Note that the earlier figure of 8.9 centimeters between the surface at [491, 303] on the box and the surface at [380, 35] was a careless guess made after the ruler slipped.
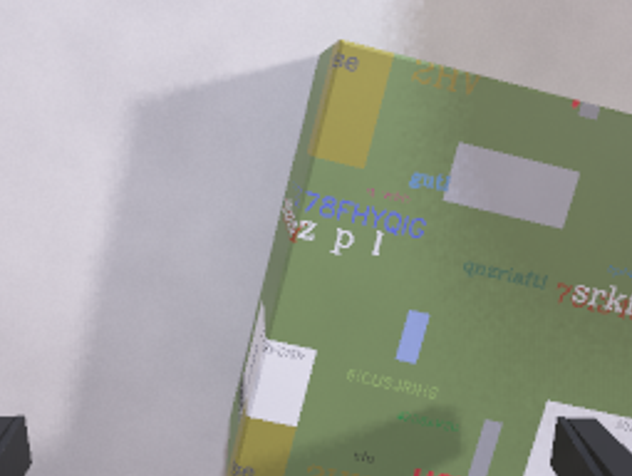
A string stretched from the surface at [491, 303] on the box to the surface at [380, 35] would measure 7.2 centimeters.
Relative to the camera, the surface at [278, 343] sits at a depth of 13.6 centimeters.
